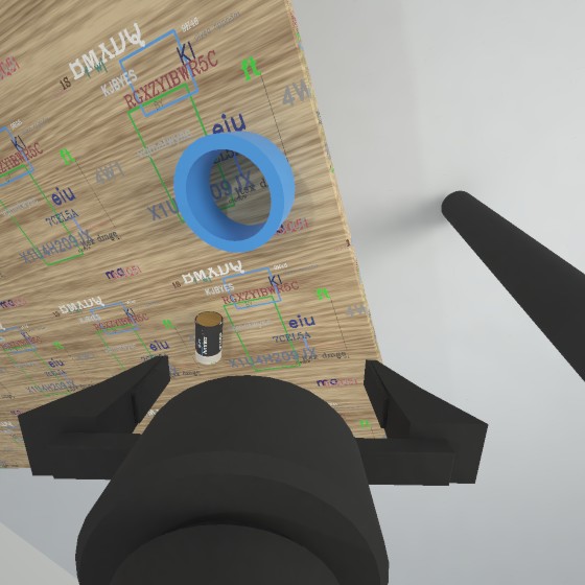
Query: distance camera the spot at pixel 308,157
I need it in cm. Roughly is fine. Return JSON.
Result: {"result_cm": 27}
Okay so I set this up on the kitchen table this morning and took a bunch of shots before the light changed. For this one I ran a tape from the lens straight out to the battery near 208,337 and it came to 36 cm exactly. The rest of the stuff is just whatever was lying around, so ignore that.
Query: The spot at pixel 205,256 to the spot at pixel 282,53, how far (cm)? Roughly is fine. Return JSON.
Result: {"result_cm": 20}
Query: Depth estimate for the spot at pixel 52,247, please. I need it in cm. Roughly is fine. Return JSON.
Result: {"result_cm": 38}
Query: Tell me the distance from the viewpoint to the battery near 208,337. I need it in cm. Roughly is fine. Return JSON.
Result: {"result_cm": 36}
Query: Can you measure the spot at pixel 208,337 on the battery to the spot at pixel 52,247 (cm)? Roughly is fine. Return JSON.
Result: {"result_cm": 23}
